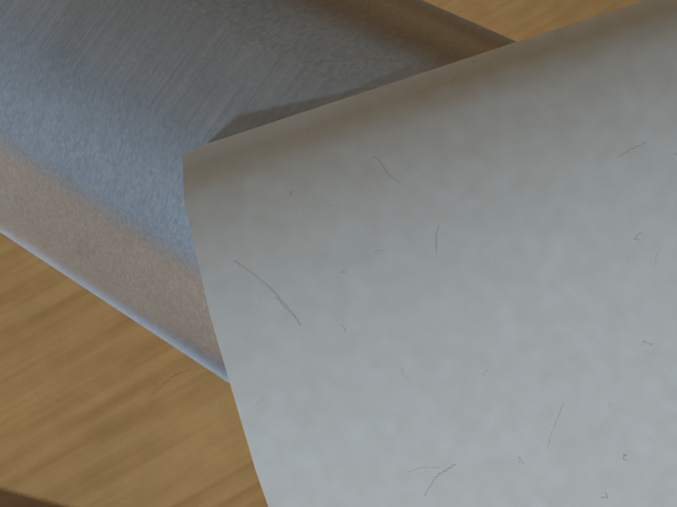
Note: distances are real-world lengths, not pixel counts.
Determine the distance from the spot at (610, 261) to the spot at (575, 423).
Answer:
It's about 20 millimeters.
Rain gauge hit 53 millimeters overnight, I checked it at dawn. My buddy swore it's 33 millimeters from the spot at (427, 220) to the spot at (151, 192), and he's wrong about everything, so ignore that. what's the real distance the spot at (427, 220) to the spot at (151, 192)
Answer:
Roughly 61 millimeters.
